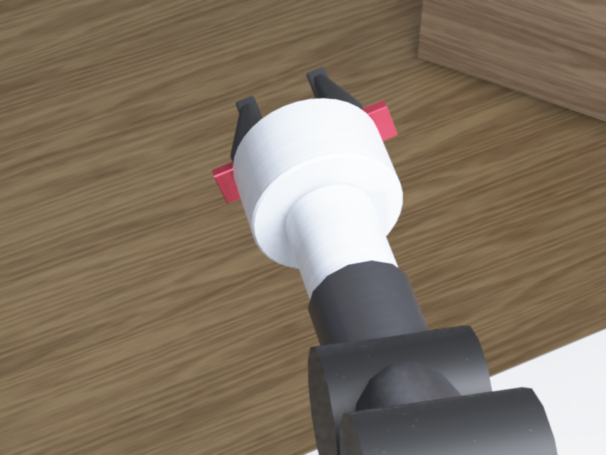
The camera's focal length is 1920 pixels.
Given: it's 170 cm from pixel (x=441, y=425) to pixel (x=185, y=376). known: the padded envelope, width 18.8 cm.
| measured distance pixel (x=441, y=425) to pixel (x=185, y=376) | 170 cm |
